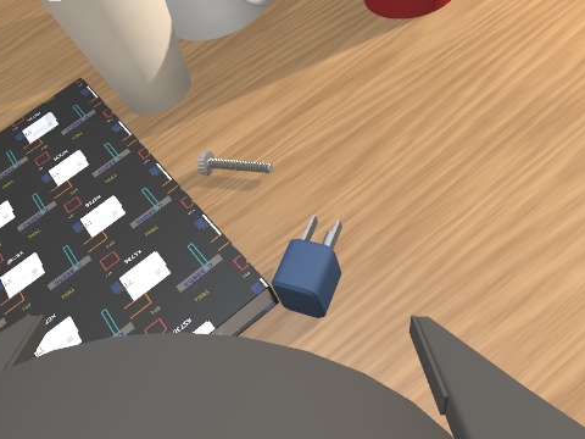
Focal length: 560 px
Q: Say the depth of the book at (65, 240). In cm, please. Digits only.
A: 30.7
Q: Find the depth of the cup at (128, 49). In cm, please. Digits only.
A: 33.1
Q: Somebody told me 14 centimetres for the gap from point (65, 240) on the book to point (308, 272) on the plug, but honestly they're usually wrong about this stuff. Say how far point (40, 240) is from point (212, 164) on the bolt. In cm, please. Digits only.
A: 10.7
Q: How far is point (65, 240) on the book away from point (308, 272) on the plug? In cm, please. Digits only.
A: 14.7
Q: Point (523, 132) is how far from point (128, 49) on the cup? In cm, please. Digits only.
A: 22.7
